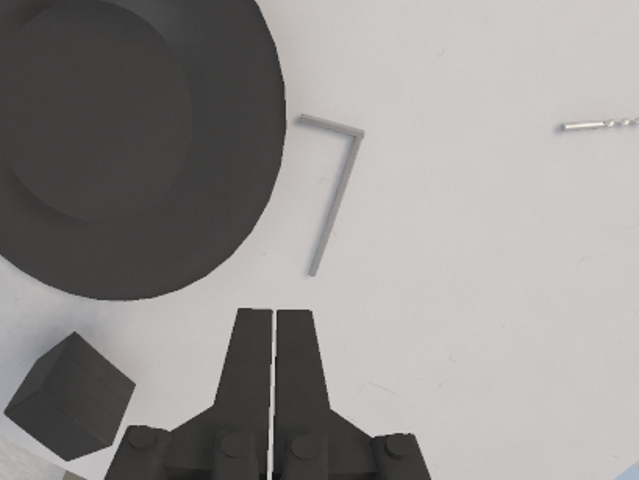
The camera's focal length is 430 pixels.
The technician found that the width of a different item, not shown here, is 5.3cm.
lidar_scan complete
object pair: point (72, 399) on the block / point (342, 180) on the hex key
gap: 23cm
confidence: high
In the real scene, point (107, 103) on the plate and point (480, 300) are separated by 26.4cm, point to point.
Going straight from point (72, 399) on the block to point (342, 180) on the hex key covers 23cm.
